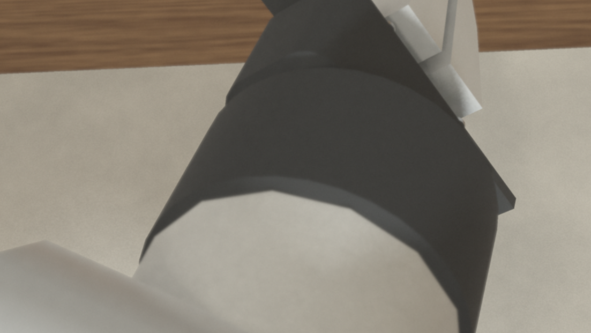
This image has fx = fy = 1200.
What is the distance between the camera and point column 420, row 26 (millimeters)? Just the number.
319

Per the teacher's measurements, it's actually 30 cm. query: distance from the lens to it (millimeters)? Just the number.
300

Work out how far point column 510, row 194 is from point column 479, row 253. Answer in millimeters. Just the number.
81

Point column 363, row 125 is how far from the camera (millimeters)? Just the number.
238

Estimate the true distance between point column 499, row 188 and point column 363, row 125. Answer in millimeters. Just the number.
89

